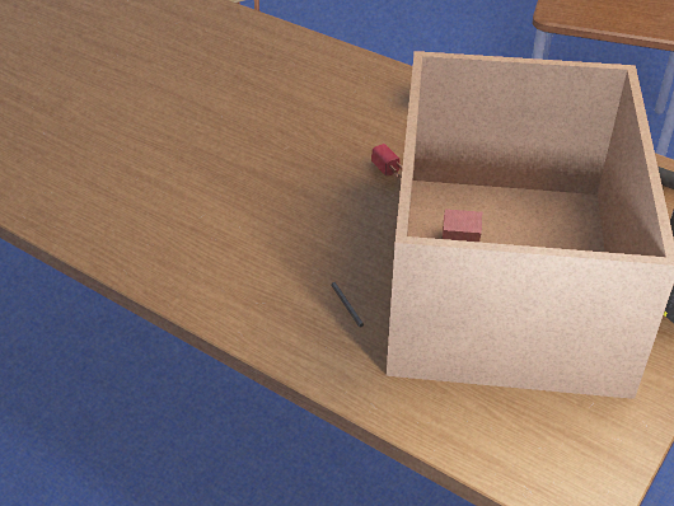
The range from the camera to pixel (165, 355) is 2.291 meters.
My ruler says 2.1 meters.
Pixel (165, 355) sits 2.1 meters from the camera.
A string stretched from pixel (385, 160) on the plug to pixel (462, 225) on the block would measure 0.176 meters.
